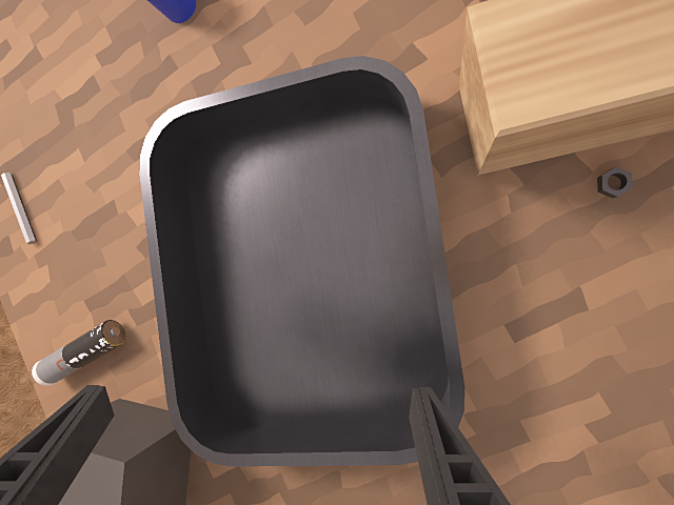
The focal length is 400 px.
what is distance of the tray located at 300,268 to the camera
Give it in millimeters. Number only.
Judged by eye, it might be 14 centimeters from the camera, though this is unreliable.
180
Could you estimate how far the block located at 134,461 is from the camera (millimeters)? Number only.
158
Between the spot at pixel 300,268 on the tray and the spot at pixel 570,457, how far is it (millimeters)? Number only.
132
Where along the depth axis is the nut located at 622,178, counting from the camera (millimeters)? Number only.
148
